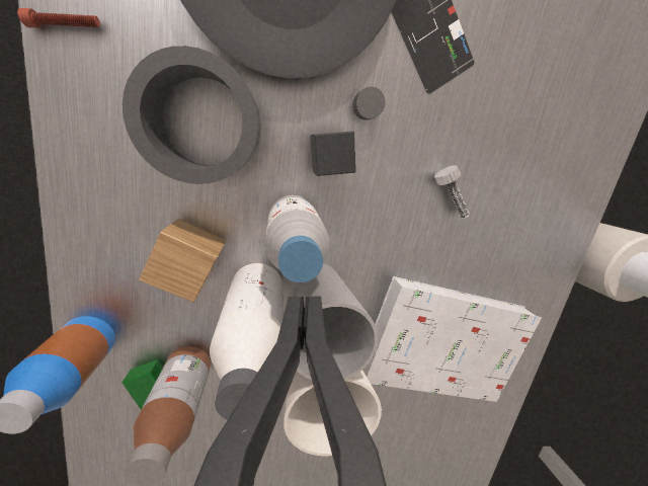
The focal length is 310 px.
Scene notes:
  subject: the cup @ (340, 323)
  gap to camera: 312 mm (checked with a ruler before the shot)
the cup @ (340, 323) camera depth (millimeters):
312
